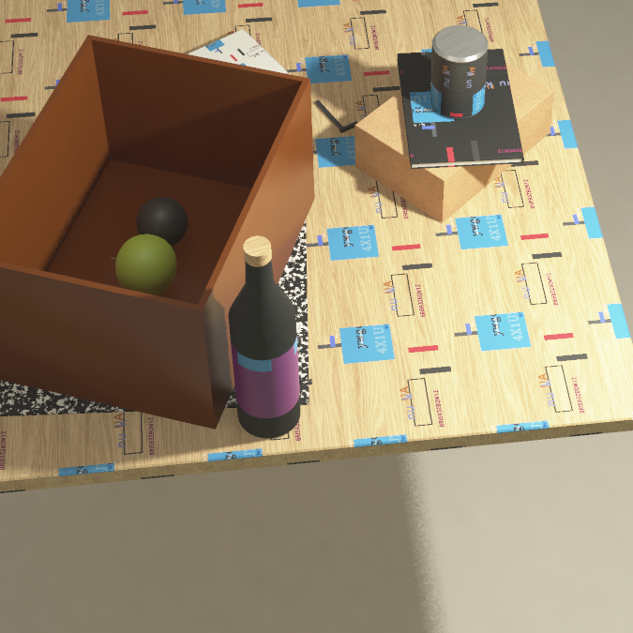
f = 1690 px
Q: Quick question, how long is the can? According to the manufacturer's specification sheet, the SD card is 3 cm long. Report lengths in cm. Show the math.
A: Distance from the camera ≈ 225.8 cm
Edges: (455, 118), (461, 26)
Size in pixels = √((461 - 455)² + (118 - 26)²) = 92 px
Real size = distance from the camera · size in pixels / focal length = 225.8 · 92 / 1690 = 12.3 cm
